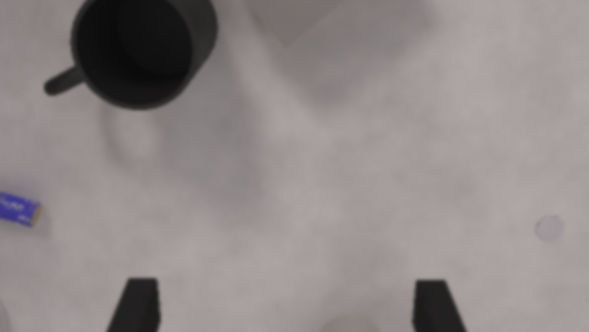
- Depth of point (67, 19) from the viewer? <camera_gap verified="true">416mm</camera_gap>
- 416mm
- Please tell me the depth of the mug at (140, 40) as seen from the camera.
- 417mm
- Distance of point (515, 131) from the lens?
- 440mm
